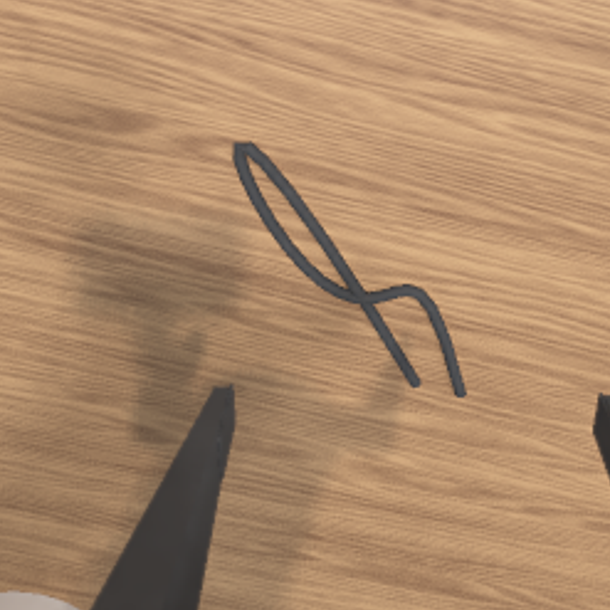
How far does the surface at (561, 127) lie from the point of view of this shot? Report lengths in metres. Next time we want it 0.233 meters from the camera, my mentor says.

Maybe 0.278 meters.

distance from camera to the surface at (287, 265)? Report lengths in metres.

Close to 0.321 meters.

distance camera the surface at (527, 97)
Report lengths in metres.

Maybe 0.272 meters.

